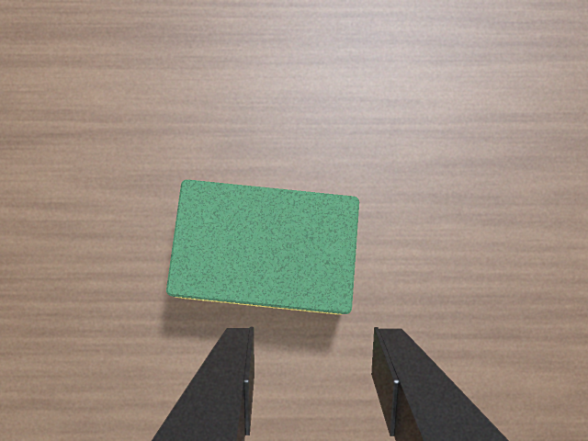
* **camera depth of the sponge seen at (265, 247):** 24.5 cm
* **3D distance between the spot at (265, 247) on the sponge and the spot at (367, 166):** 8.2 cm
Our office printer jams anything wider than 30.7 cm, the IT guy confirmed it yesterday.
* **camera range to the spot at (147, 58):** 29.3 cm
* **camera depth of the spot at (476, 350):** 27.2 cm
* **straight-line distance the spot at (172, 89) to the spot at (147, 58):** 2.5 cm
